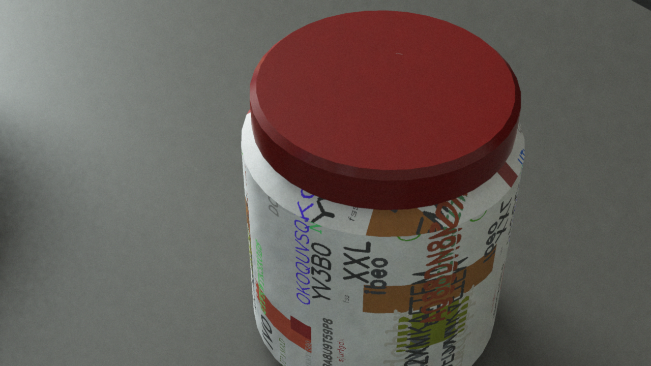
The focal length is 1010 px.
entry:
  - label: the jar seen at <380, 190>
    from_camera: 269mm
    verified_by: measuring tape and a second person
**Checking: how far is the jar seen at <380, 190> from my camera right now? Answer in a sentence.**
You said it's 269mm.

